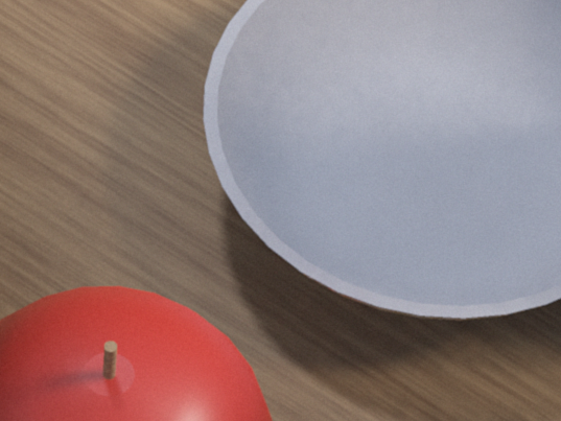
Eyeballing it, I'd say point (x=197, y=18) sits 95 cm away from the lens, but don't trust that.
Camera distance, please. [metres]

0.812 meters

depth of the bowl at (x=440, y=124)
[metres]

0.795 meters

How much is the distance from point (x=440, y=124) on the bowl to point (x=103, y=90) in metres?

0.077 meters

